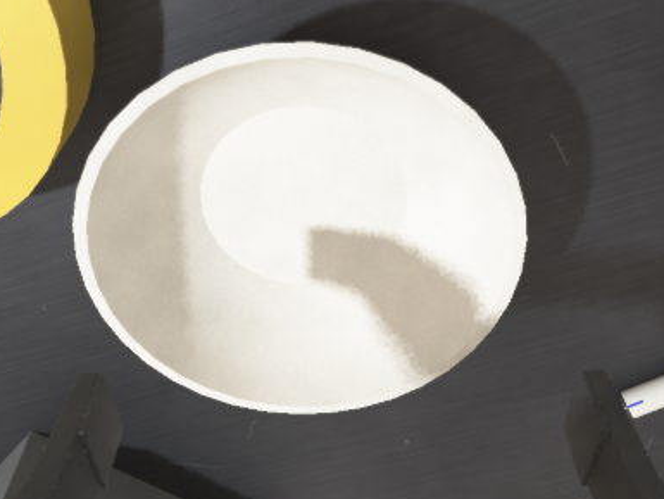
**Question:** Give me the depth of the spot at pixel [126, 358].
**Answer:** 9.1 inches.

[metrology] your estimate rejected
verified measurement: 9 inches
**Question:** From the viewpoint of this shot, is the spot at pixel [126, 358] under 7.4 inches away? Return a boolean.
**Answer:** False

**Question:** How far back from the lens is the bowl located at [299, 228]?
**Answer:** 7.7 inches.

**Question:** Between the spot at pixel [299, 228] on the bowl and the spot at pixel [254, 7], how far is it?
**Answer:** 2.4 inches.

